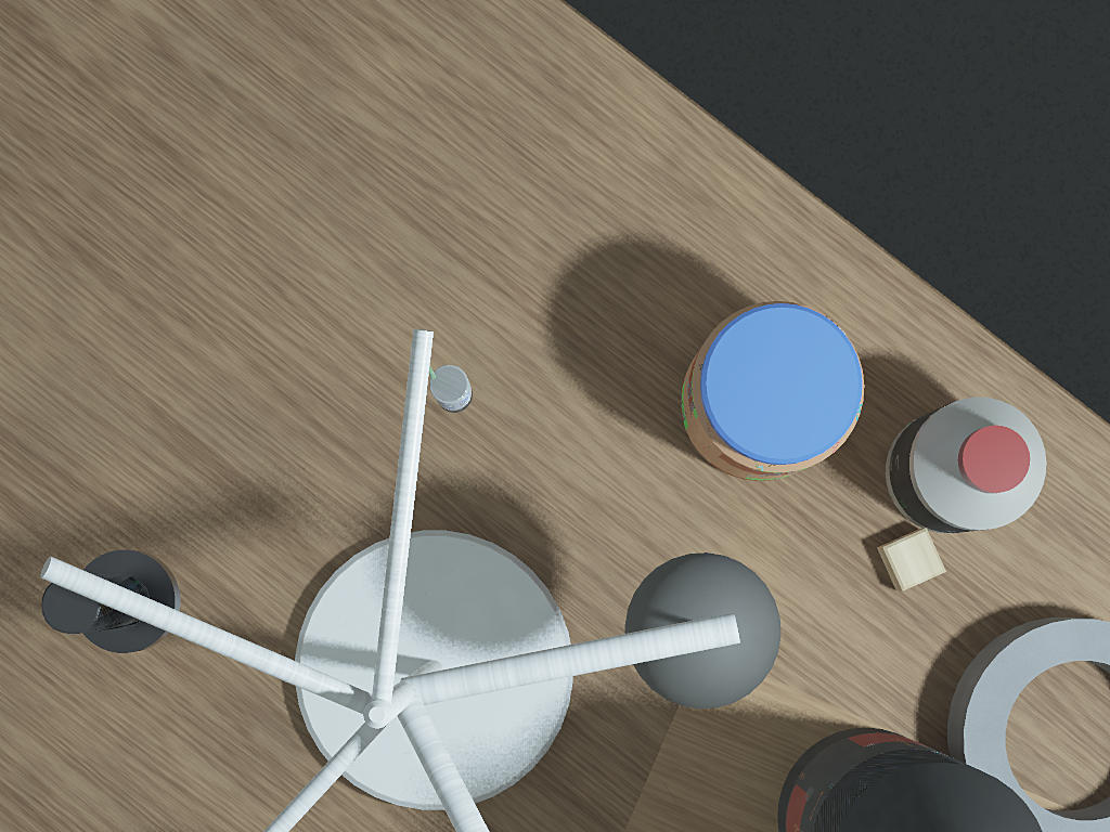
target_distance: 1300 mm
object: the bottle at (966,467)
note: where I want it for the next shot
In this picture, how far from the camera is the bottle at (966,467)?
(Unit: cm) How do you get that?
True span: about 5.9 cm
Edges: (950, 404), (981, 528)
Span in pixels = sqrt((981 - 950)^2 + (528 - 404)^2) = 128 px
Focal length: about 2450 px
Depth = focal length * true span / span in pixels = 2450 * 5.9 / 128 = 112.9 cm
